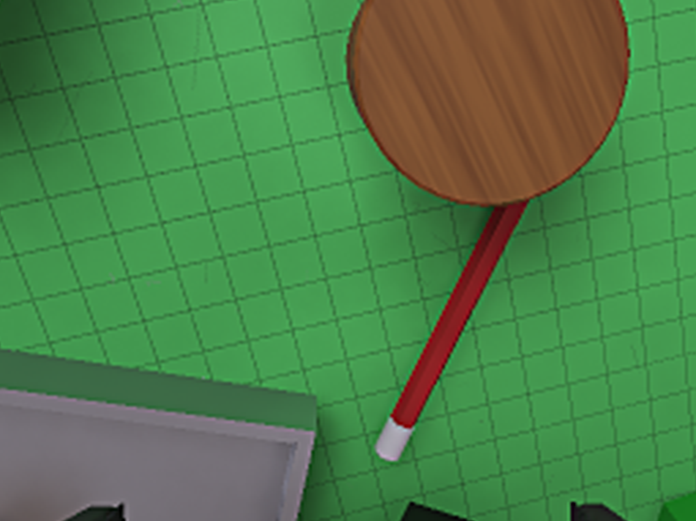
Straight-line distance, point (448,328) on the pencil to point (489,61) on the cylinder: 96 mm.
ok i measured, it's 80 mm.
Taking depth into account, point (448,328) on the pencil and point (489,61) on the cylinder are 80 mm apart.
